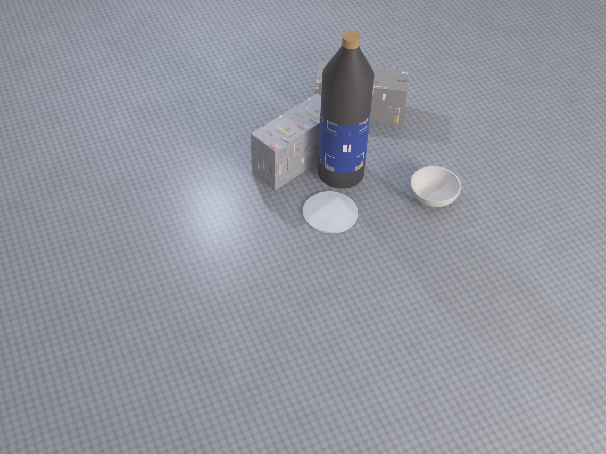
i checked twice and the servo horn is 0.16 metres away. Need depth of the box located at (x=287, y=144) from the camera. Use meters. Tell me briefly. Depth: 1.61 metres.
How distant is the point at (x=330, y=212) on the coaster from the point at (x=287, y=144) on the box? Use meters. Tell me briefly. Estimated: 0.14 metres.
